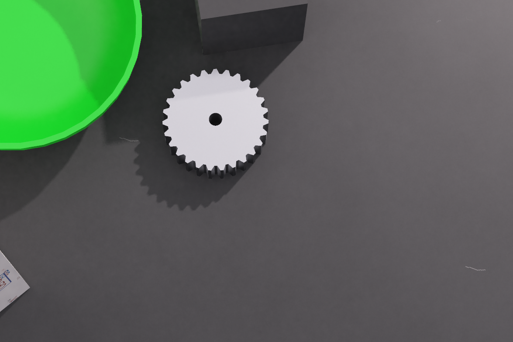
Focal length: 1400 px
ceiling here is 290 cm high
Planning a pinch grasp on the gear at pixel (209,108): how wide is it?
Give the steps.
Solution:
Depth ≈ 70.6 cm
Edges: (162, 123), (268, 123)
Size in pixels = 268 - 162 = 106 px
Physical size = depth × size in pixels / focal length = 70.6 × 106 / 1400 = 5.3 cm
